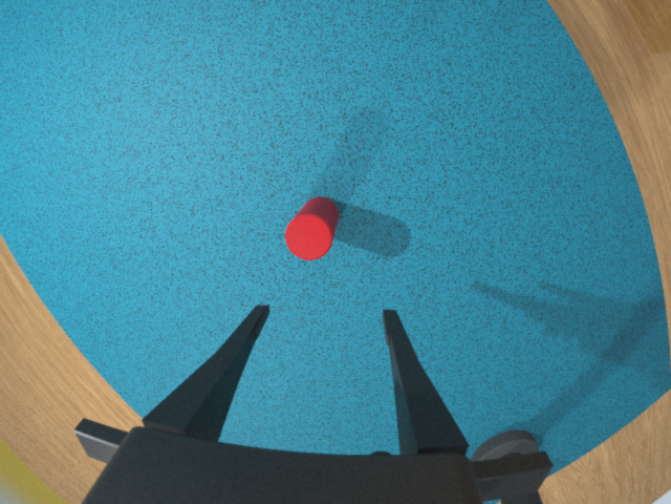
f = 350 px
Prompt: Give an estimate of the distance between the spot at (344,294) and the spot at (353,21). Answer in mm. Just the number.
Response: 233

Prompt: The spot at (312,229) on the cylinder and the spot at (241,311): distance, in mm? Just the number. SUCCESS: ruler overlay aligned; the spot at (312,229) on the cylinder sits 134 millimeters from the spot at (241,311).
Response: 134

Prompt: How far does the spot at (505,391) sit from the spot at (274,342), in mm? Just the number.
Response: 237

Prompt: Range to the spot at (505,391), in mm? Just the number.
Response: 307

